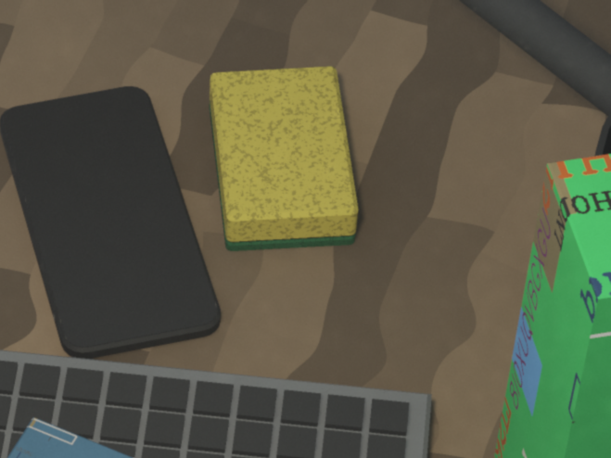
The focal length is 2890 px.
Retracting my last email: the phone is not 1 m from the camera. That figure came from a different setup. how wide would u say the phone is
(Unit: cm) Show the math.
Depth ≈ 132.8 cm
Endpoints: (33, 243), (184, 200)
Apparent span = √((184 − 33)² + (243 − 200)²) = 157 px
Physical span = depth × apparent span / focal length = 132.8 × 157 / 2890 = 7.2 cm
